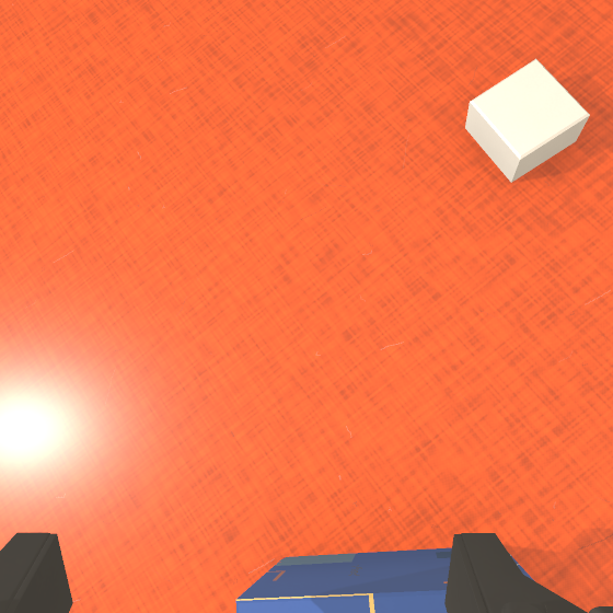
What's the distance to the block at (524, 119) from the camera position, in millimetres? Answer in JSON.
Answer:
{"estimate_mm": 201}
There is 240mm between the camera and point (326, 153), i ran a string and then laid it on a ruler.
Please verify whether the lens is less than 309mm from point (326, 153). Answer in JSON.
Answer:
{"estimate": true}
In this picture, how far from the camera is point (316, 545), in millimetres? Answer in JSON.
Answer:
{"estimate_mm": 201}
